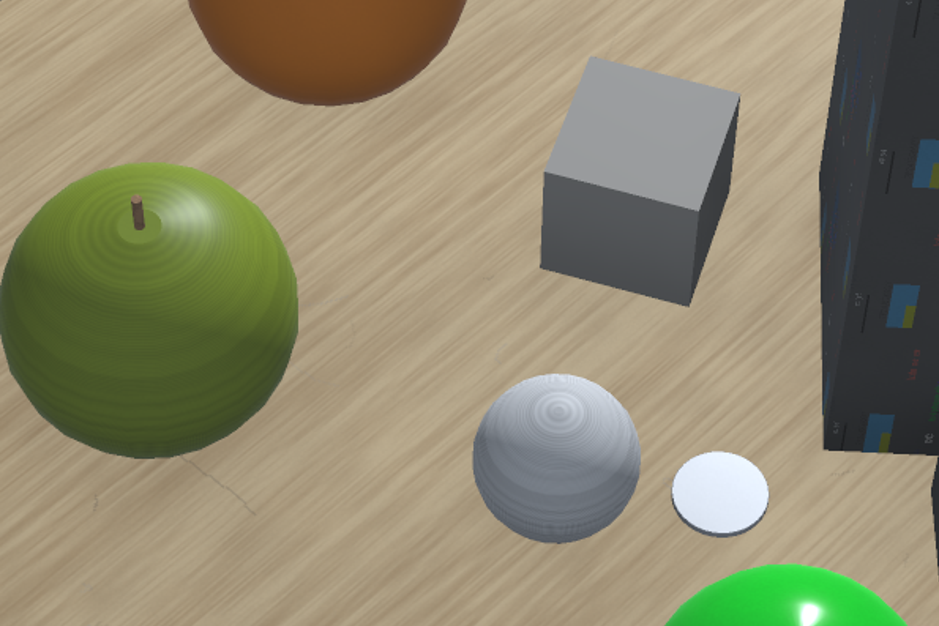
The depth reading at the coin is 76.7 cm.
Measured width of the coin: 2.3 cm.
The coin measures 2.3 cm across.
